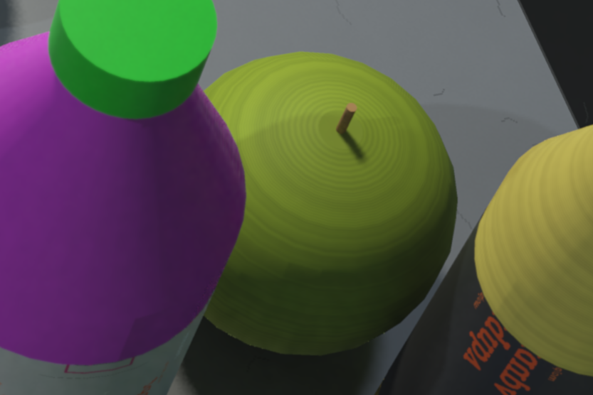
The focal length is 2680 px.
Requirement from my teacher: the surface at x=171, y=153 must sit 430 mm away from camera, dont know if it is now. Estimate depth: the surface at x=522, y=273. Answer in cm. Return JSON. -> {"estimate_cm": 58.4}
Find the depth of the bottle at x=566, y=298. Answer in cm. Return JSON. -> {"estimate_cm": 57.9}
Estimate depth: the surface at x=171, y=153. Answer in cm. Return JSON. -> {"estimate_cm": 51.9}
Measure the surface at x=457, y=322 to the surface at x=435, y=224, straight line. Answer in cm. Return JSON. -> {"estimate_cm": 4.5}
